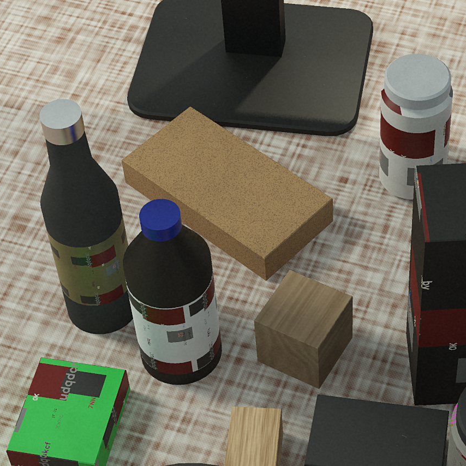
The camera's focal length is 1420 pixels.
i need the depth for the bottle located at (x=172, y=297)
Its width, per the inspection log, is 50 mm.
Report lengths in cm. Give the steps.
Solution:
True size = 5.0 cm (from the question)
Edge pixels: (129, 299), (214, 283)
Size in the image = √((214 − 129)² + (299 − 283)²) = 86 px
Depth = focal length × true size / size in the image = 1420 × 5.0 / 86 = 82.6 cm
